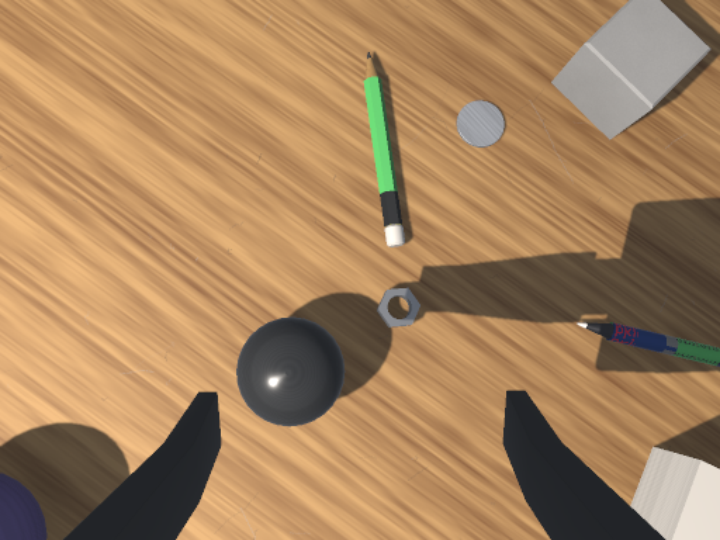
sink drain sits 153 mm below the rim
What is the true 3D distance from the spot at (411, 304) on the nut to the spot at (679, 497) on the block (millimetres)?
Roughly 129 mm.
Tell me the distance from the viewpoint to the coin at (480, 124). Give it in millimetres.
Roughly 283 mm.
